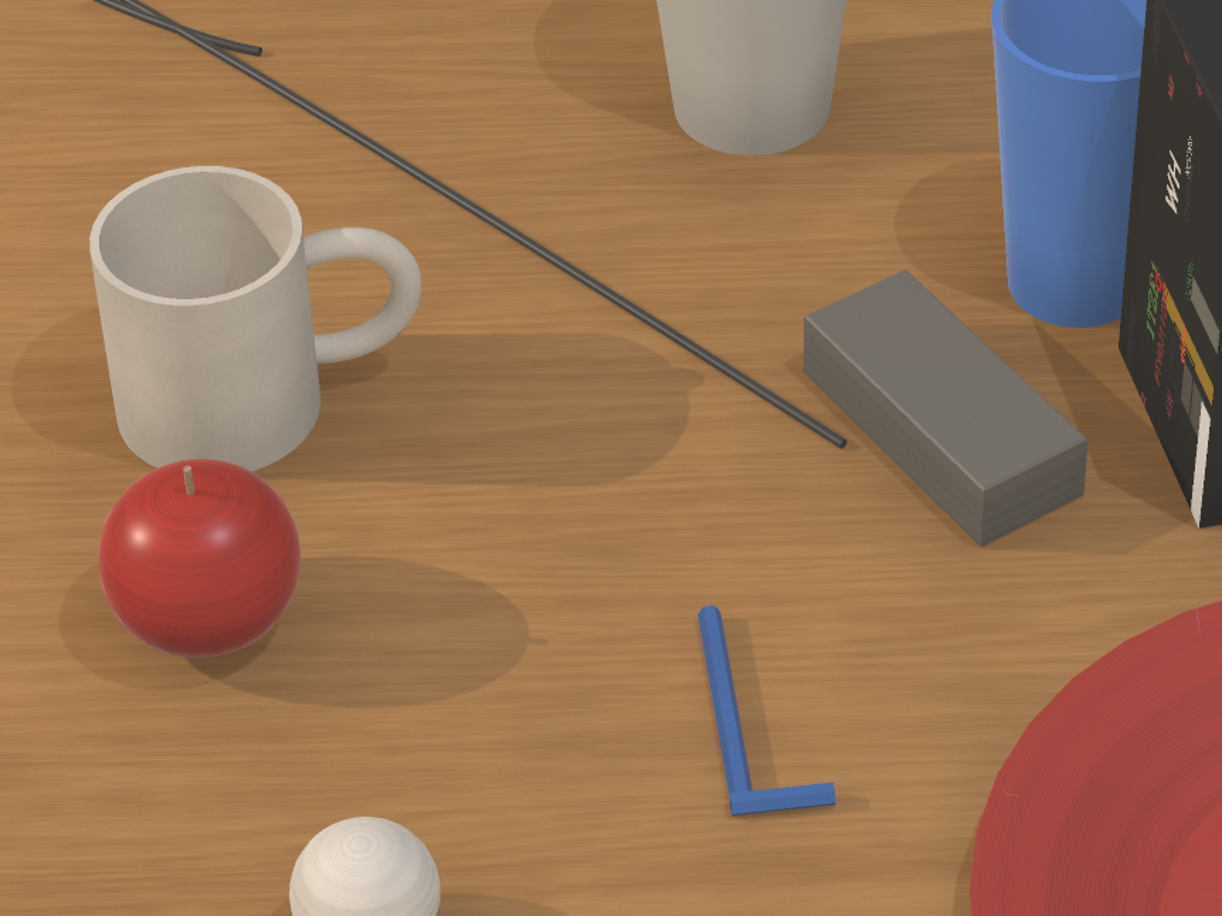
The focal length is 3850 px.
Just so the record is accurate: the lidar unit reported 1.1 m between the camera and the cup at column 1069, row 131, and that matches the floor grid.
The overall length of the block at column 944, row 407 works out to 0.09 m.
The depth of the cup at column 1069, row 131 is 1.1 m.
